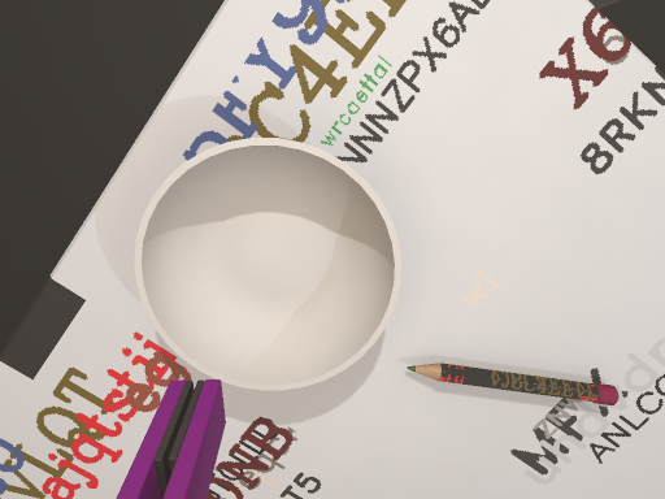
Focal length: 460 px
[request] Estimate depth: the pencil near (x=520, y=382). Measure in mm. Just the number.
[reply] 245
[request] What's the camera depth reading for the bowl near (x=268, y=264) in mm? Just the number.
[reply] 231
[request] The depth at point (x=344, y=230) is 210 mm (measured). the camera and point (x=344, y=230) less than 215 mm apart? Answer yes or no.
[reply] Yes
